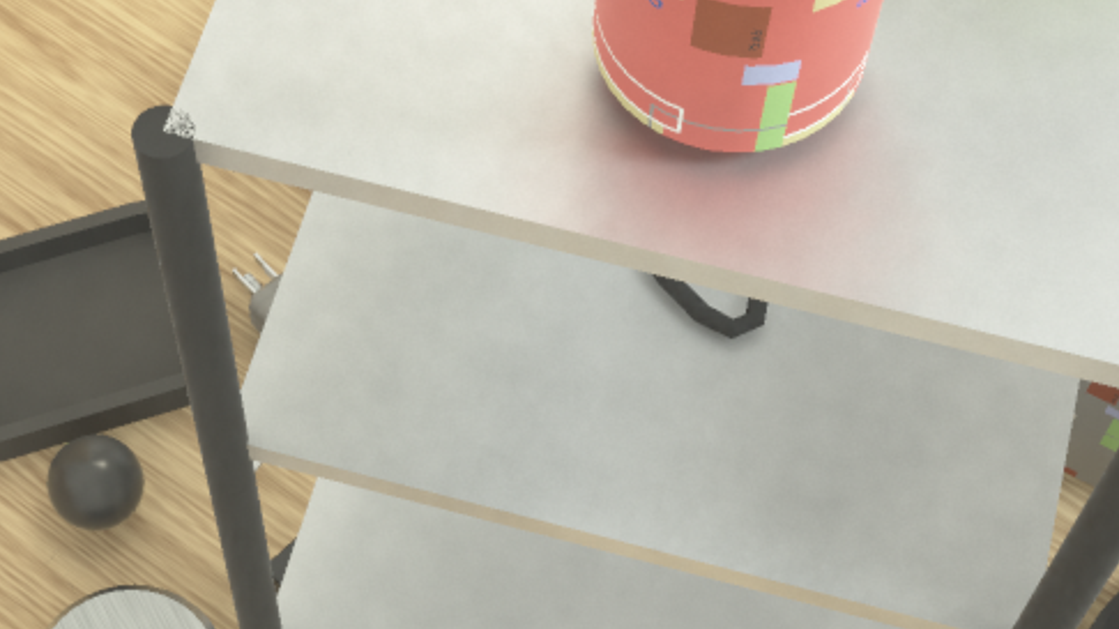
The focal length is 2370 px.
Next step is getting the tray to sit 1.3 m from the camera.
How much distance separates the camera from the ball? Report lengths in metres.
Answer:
1.026 m
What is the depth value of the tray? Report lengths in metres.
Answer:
1.102 m
